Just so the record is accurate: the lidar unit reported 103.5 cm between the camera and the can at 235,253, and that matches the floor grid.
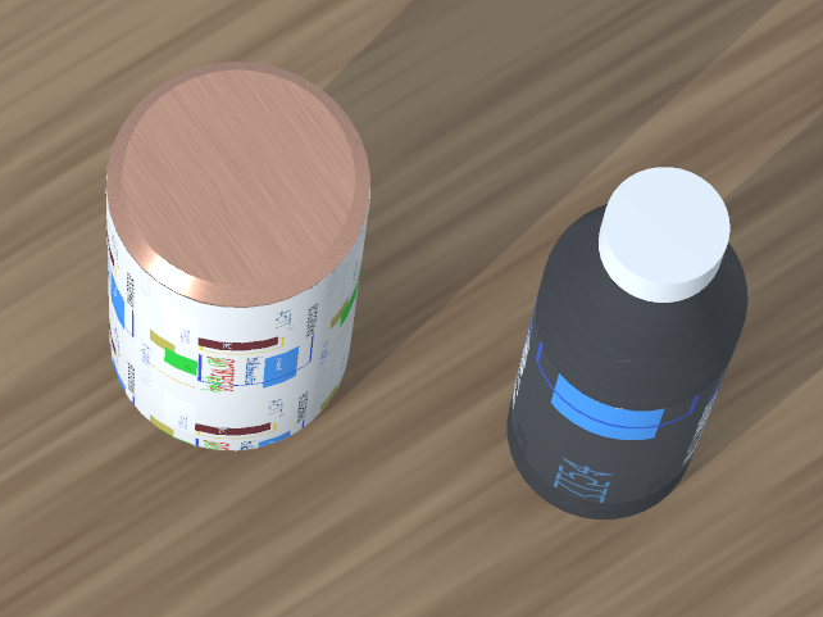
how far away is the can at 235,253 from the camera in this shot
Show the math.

Depth ≈ 103.5 cm, as given
No estimate is needed, so the answer is 103.5 cm.
